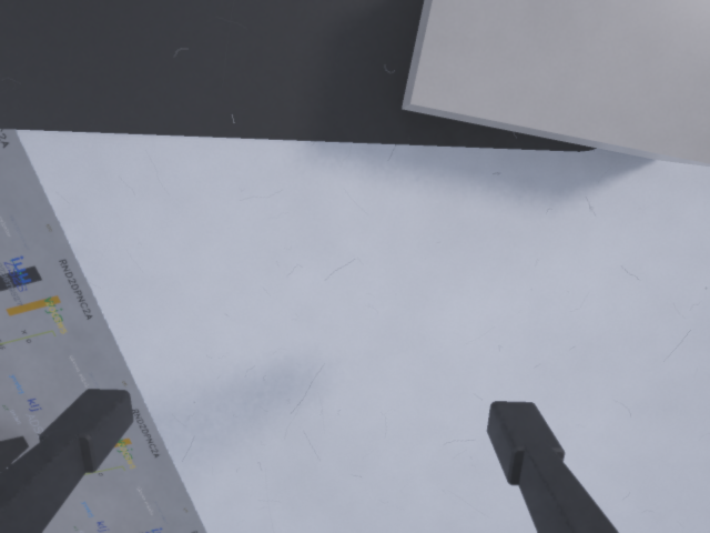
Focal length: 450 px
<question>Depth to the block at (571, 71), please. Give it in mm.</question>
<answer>112mm.</answer>
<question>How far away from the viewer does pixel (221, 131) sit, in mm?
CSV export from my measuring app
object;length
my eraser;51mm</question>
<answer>157mm.</answer>
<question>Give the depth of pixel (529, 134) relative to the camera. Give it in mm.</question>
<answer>153mm.</answer>
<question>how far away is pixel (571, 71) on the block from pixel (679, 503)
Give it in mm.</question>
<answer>198mm.</answer>
